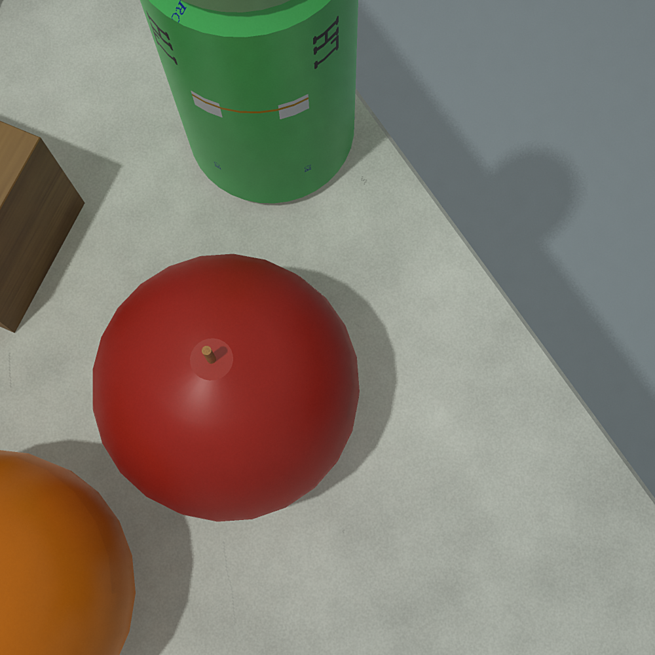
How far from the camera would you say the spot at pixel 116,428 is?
26.6 centimetres
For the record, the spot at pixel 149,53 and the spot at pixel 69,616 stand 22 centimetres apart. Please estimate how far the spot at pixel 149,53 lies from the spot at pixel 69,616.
22 centimetres
